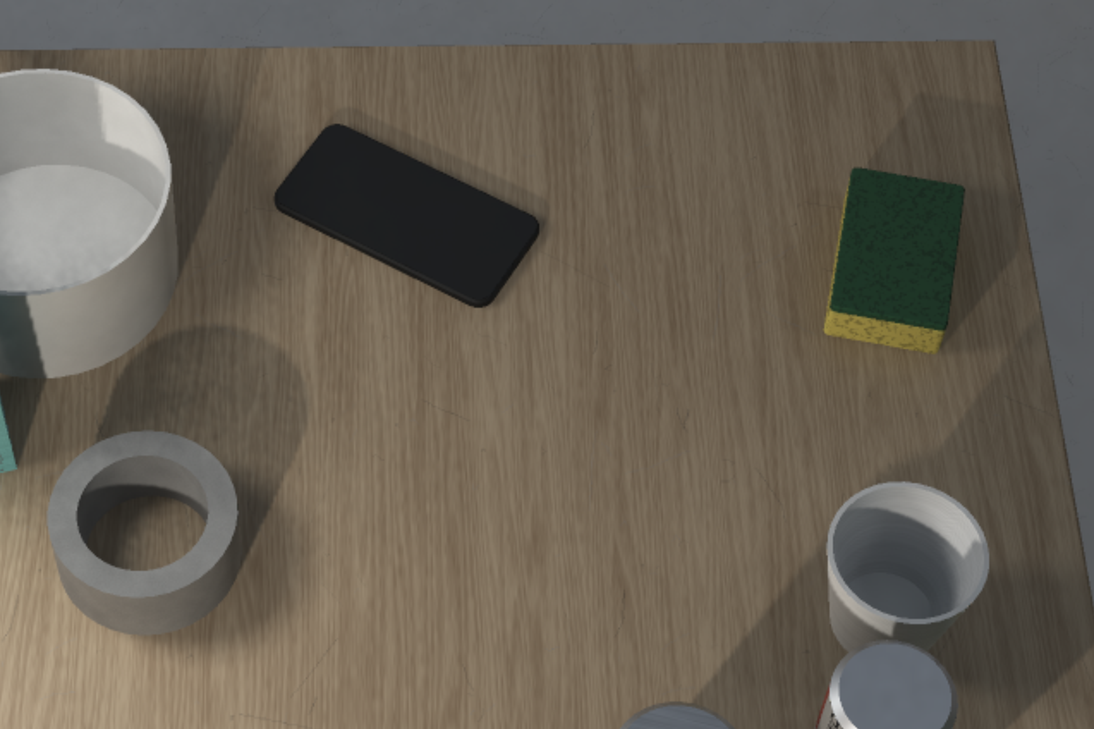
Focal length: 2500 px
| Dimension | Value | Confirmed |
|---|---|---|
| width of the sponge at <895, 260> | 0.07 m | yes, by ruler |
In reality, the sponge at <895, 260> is 0.07 m wide.
